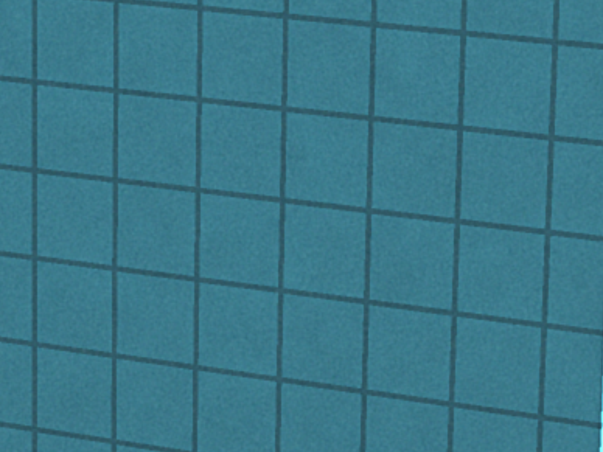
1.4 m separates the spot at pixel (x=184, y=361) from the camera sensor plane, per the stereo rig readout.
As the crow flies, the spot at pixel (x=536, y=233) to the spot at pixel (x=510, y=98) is 0.06 m.
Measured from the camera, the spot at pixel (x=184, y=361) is 1.4 m away.
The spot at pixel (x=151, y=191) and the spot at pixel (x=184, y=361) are 0.08 m apart.
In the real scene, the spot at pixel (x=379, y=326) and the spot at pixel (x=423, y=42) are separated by 0.12 m, point to point.
